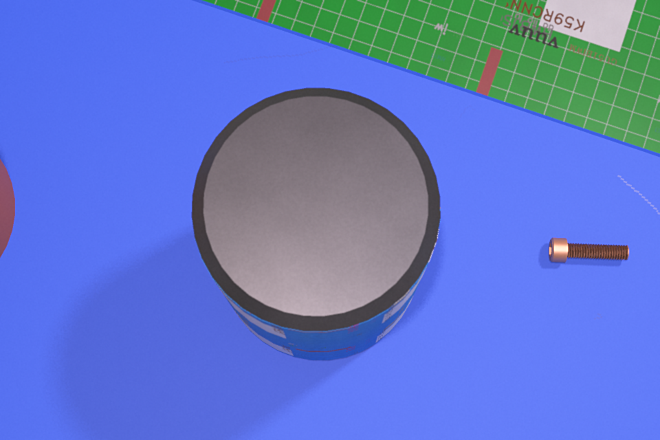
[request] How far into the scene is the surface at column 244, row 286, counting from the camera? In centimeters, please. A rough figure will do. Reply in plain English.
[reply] Looks like 35 cm.
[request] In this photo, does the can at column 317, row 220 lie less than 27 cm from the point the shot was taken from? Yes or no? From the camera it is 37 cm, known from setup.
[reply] No.
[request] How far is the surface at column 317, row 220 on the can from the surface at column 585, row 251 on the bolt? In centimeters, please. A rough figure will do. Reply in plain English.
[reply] Straight line: 15 cm.
